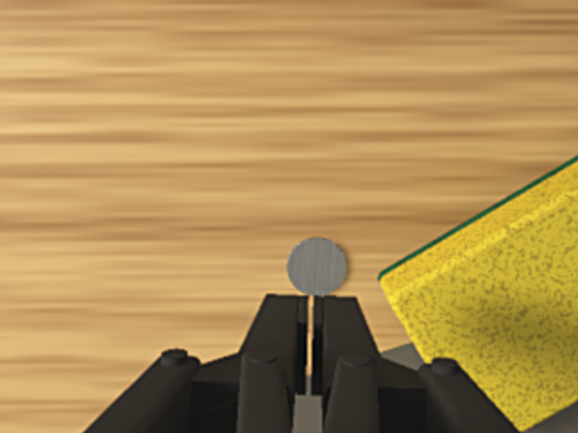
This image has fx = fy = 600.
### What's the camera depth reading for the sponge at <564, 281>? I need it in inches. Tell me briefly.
The depth of the sponge at <564, 281> is 8.1 inches.

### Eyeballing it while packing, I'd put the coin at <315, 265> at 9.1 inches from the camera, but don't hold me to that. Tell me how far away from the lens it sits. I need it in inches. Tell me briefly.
The camera depth at the coin at <315, 265> is 9.4 inches.

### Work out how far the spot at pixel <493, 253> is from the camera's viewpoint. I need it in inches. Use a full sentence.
In camera coordinates, the spot at pixel <493, 253> has a depth of 8 inches.

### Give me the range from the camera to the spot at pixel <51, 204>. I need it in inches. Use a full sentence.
In camera coordinates, the spot at pixel <51, 204> has a depth of 9.3 inches.

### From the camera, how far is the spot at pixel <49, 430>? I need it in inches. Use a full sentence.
Seen from the camera, the spot at pixel <49, 430> lies at a depth of 9.9 inches.

